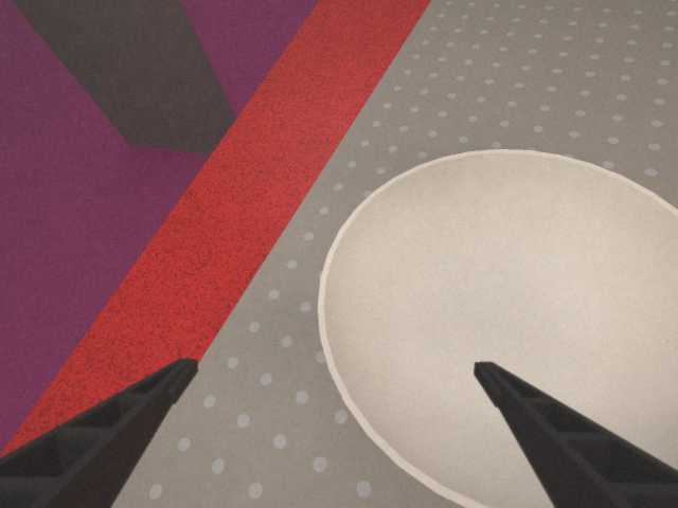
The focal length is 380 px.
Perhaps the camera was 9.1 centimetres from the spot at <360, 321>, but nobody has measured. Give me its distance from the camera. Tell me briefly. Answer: The camera is 20.1 centimetres from the spot at <360, 321>.
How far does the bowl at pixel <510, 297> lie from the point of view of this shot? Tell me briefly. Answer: Approximately 21.2 centimetres.
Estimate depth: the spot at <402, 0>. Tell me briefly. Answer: I'd say 41.5 centimetres.
